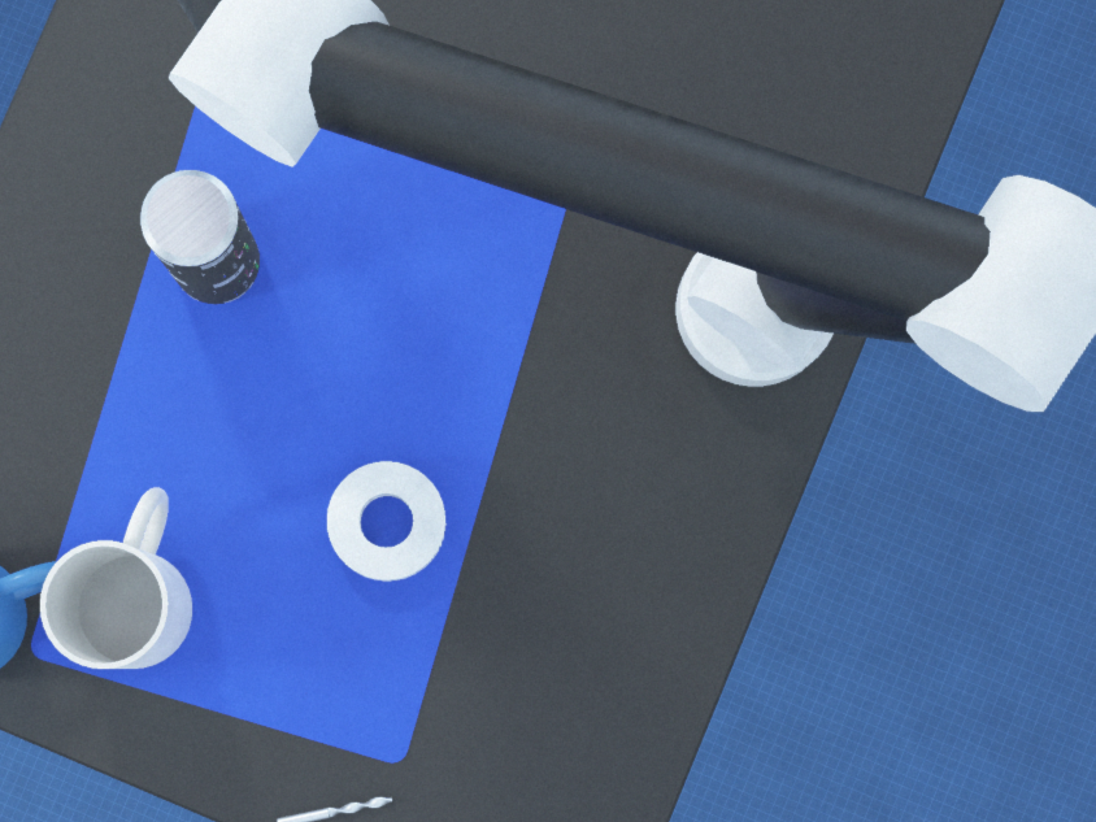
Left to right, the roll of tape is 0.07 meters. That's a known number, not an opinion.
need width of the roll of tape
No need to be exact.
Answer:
The roll of tape has a width of 0.07 meters.
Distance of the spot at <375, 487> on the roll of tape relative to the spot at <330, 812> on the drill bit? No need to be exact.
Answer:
In the real scene, the spot at <330, 812> on the drill bit and the spot at <375, 487> on the roll of tape are separated by 0.2 meters, point to point.
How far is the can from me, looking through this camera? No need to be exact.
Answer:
The can sits 1.21 meters from the camera.
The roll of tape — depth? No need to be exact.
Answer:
Seen from the camera, the roll of tape lies at a depth of 1.32 meters.
